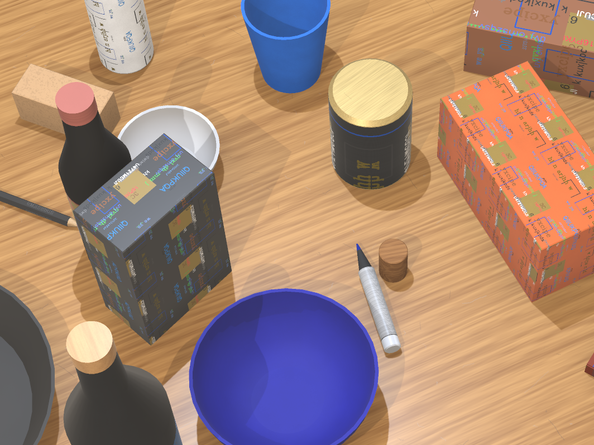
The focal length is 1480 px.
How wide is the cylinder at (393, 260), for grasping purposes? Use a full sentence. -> Edge to edge, the cylinder at (393, 260) spans 2.4 centimetres.
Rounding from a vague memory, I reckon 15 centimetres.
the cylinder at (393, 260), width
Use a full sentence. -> The cylinder at (393, 260) has a width of 2.4 centimetres.
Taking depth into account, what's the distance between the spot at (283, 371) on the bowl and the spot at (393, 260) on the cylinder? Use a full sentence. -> From the spot at (283, 371) on the bowl to the spot at (393, 260) on the cylinder it is 13.5 centimetres.
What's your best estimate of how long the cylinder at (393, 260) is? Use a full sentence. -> The longest visible dimension of the cylinder at (393, 260) is 4.1 centimetres.
